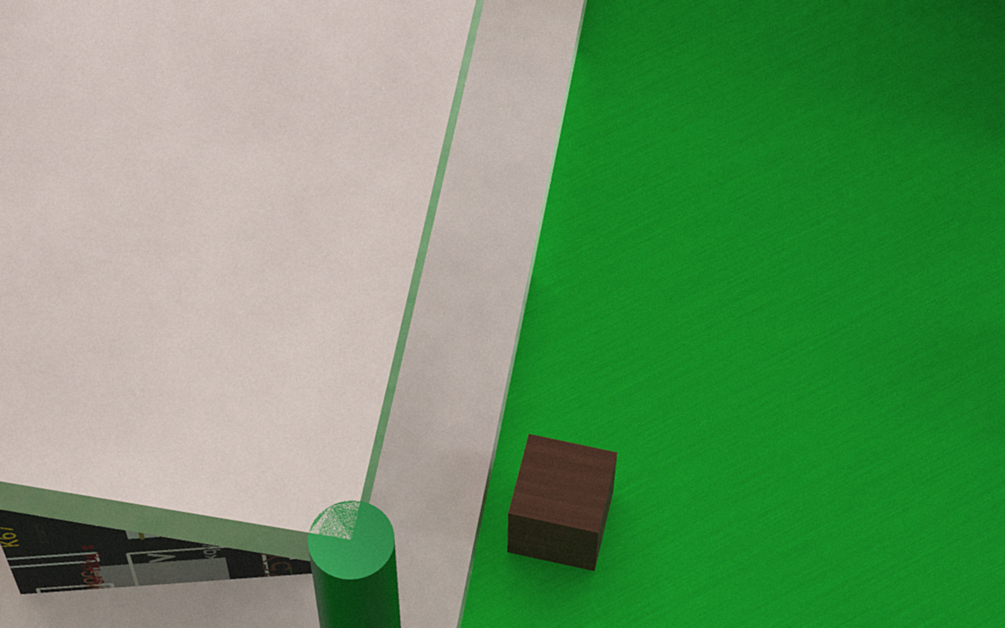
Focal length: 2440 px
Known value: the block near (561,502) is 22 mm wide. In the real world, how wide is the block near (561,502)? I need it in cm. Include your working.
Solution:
Physical size = 2.2 cm, as given
Answer: 2.2 cm
